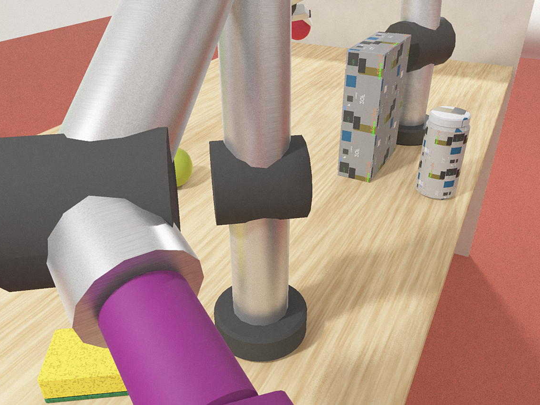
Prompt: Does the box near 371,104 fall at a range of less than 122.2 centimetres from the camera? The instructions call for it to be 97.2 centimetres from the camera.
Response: Yes.

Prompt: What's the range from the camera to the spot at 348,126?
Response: Its depth is about 84.4 centimetres.

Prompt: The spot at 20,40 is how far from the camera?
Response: The depth is 518.3 centimetres.

